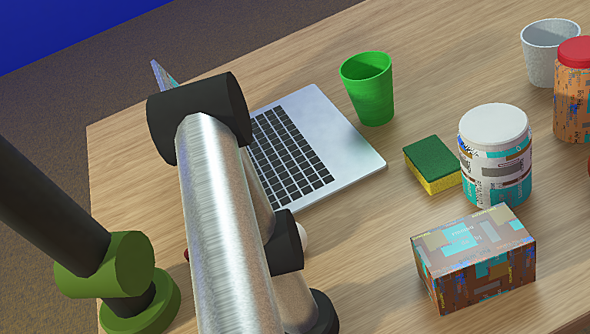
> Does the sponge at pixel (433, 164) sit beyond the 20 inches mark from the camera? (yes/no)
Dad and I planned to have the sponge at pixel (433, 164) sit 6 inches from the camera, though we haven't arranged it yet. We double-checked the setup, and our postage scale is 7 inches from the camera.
yes
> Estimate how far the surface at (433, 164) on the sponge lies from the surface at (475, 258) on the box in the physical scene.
As the crow flies, the surface at (475, 258) on the box to the surface at (433, 164) on the sponge is 8 inches.
